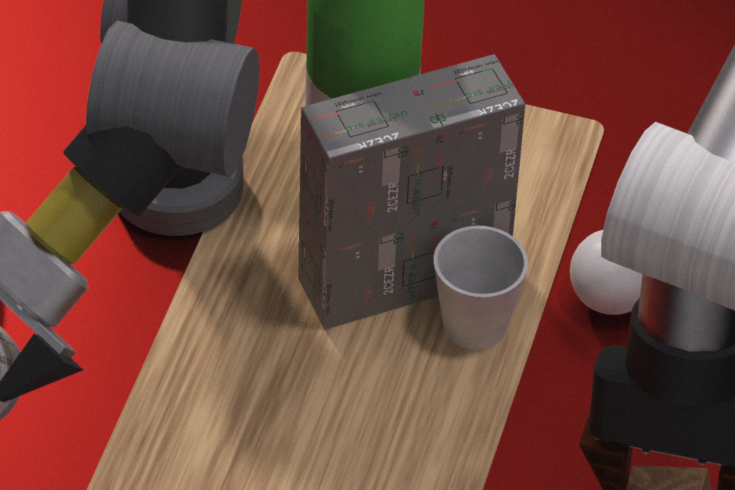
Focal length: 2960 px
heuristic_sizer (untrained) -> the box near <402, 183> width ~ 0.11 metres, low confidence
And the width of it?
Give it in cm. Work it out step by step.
Depth ~ 224.7 cm
Opposite edges: (299, 222), (519, 161)
Size in the image = sqrt((519 - 299)**2 + (222 - 161)**2) = 228 px
Actual size = depth * size in the image / focal length = 224.7 * 228 / 2960 = 17.3 cm
